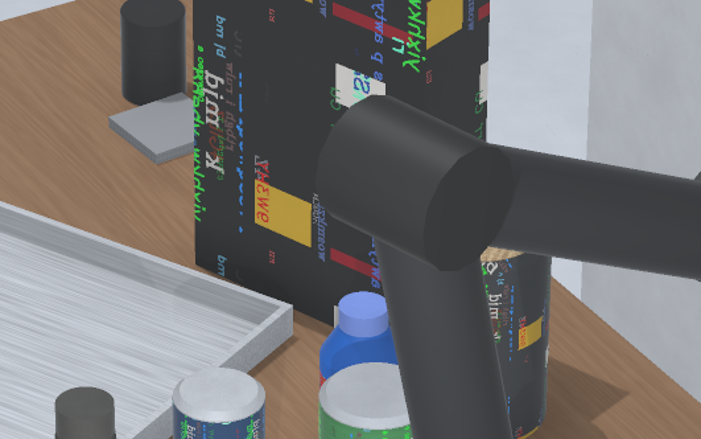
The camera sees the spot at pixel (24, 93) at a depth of 3.36 m.
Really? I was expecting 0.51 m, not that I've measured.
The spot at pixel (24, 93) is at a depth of 3.36 m.
